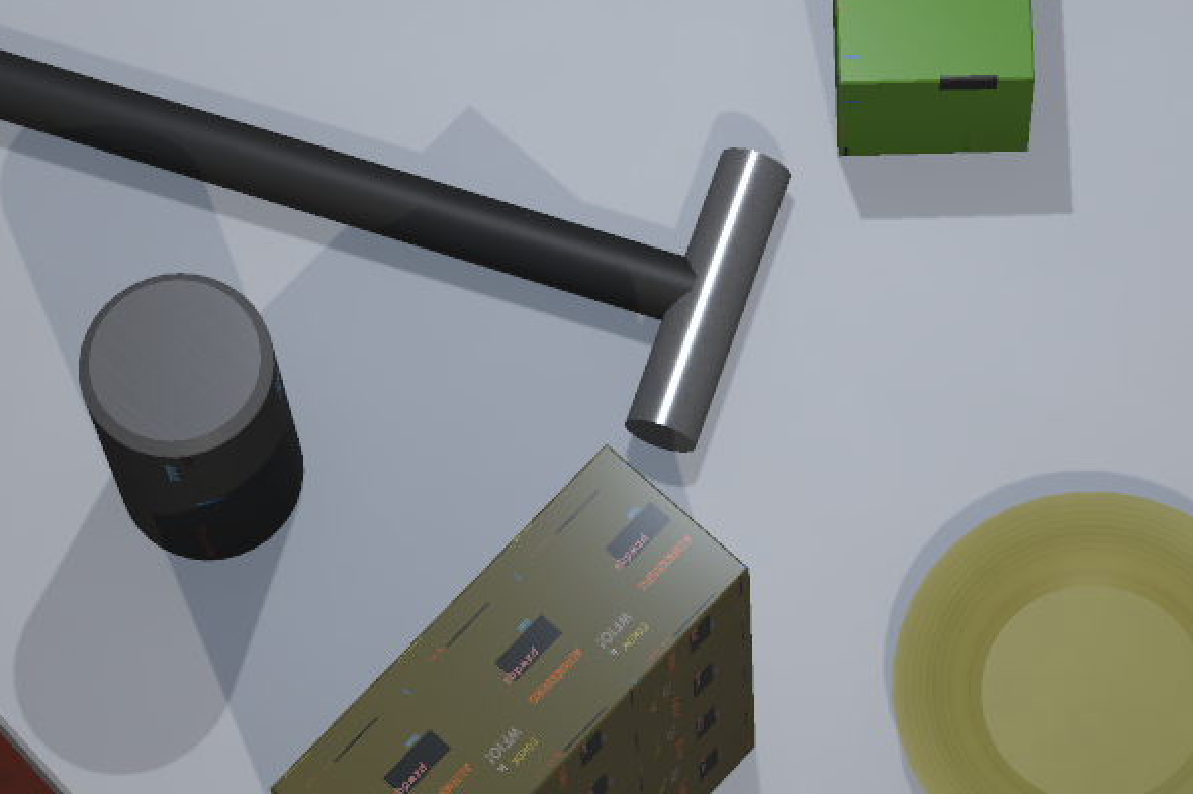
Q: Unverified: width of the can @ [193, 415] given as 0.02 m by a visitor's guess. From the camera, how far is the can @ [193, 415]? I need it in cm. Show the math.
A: Actual size ~ 6.4 cm
Edge pixels: (104, 446), (284, 386)
Size in the image = sqrt((284 - 104)**2 + (446 - 386)**2) = 190 px
Focal length ~ 5170 px
Distance from the camera = focal length * actual size / size in the image = 5170 * 6.4 / 190 = 174.1 cm
